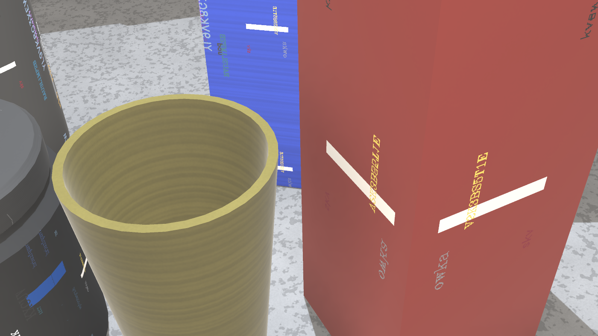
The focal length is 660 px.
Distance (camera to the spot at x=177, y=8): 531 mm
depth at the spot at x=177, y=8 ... 531 mm.
